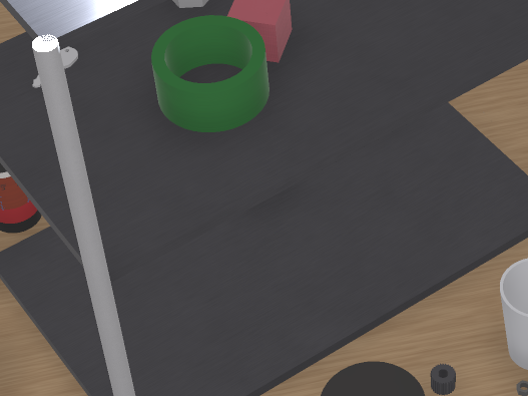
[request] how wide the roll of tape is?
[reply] Maybe 0.1m.
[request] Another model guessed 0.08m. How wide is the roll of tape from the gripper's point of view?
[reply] It's about 0.1m across.
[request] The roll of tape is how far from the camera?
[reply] Somewhere near 1.45m.
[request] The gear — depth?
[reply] Depth: 1.6m.
